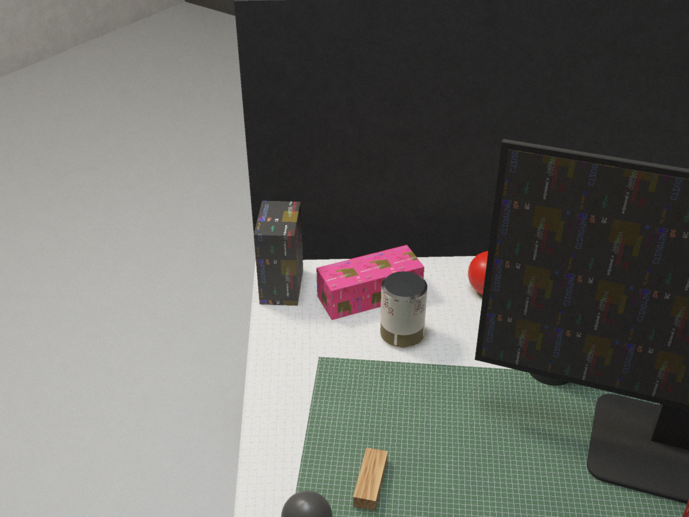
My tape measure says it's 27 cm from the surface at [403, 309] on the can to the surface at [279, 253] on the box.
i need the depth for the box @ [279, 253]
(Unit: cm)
About 161.7 cm
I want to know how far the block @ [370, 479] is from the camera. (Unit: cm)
About 131.9 cm
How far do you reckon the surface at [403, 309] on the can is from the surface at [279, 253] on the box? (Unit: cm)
27 cm
